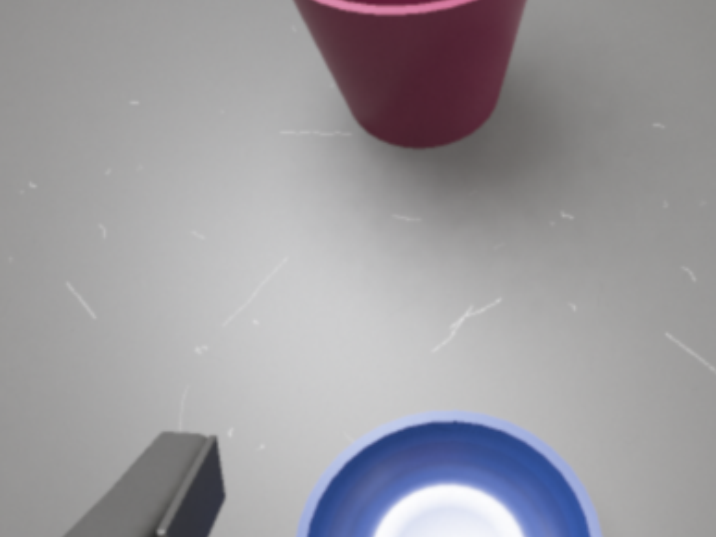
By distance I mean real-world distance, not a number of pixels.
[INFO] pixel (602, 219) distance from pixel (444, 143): 0.064 m
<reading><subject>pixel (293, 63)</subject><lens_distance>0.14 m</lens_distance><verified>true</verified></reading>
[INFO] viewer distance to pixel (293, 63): 0.14 m
